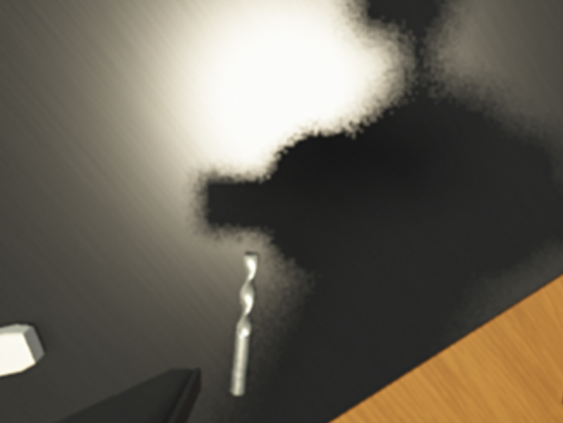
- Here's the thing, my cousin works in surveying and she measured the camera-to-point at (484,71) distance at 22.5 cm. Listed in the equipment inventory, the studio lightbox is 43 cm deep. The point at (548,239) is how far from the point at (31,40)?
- around 19.7 cm
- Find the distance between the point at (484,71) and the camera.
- 22.5 cm
